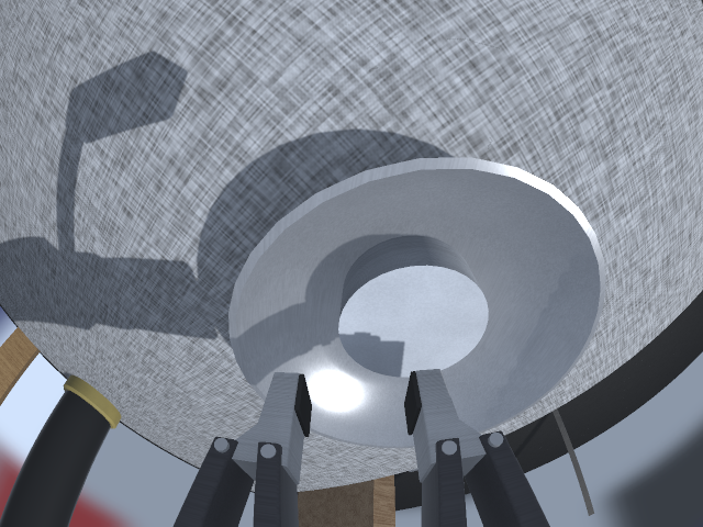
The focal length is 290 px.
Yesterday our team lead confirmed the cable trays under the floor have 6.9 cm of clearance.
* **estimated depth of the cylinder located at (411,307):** 10 cm.
